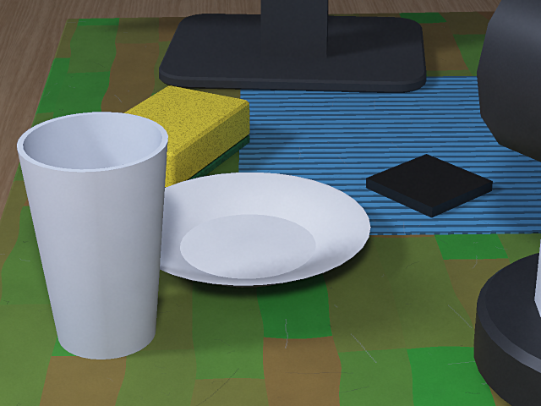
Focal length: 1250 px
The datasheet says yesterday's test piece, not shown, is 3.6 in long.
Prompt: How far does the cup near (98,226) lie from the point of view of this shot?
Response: 24.3 in

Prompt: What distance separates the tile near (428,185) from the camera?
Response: 32.6 in

